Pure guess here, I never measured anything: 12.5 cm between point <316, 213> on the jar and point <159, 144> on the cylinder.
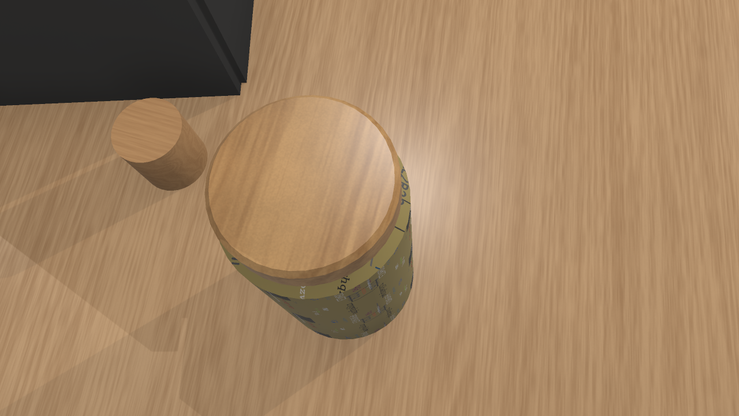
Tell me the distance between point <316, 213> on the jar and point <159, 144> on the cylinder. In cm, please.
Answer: 16 cm.
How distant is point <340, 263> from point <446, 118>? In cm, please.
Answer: 18.8 cm.
